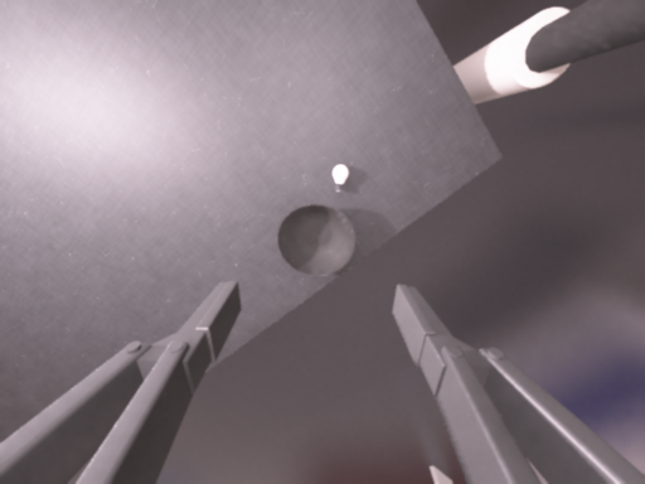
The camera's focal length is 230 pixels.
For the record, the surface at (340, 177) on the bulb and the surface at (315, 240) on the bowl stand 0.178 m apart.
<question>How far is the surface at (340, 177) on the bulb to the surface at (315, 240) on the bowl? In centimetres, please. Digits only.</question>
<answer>17.8</answer>
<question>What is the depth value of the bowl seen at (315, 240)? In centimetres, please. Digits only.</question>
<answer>61.1</answer>
